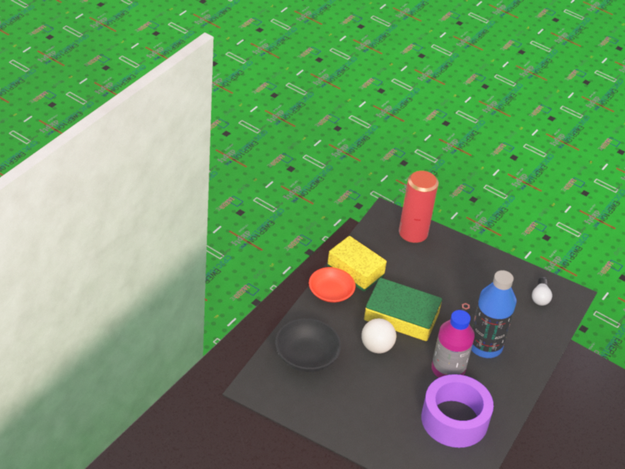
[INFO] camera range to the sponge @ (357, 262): 2.22 metres.
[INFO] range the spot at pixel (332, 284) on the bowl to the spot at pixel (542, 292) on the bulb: 0.36 metres.
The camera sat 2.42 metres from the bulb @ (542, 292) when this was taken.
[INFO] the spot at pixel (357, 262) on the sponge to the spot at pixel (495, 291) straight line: 0.3 metres.
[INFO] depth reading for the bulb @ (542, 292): 2.42 metres.
